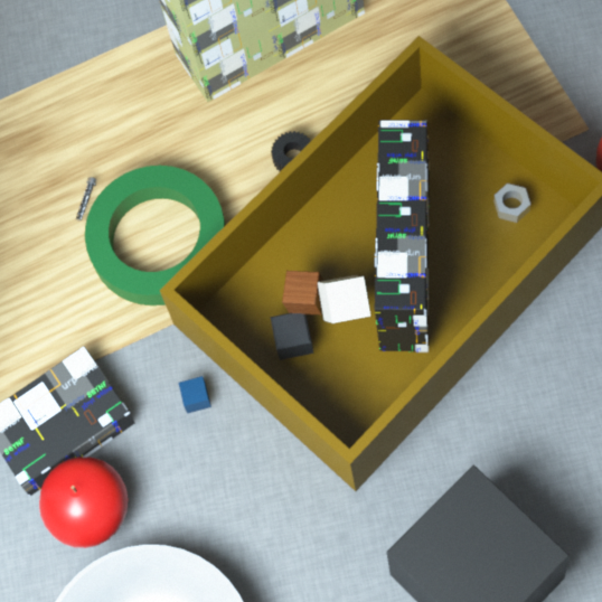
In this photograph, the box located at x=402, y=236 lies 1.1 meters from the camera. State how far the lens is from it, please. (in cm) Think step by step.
Depth = 110.0 cm (from the question)
No estimate is needed, so the answer is 110.0 cm.
